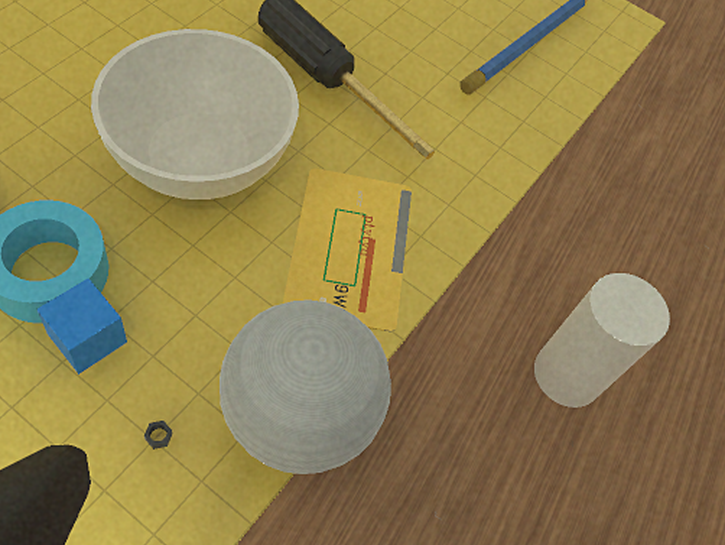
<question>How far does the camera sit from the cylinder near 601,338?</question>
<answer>~11.9 inches.</answer>
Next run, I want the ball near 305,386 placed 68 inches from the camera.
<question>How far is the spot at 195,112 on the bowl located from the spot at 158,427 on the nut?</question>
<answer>~6.7 inches.</answer>
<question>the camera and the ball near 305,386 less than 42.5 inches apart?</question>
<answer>Yes.</answer>
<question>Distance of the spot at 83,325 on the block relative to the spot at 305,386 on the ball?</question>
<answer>~4.1 inches.</answer>
